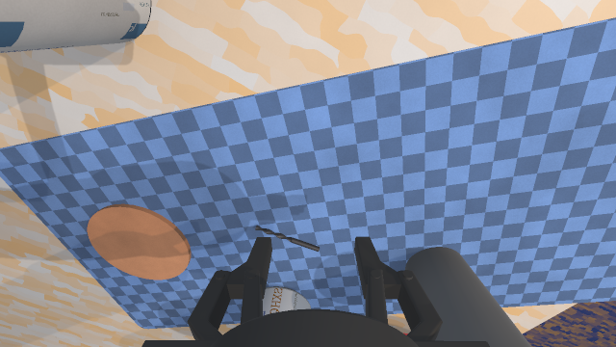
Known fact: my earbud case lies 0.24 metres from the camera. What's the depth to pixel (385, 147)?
0.174 metres.
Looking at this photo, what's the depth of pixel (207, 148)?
0.183 metres.
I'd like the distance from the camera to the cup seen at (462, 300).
0.168 metres.
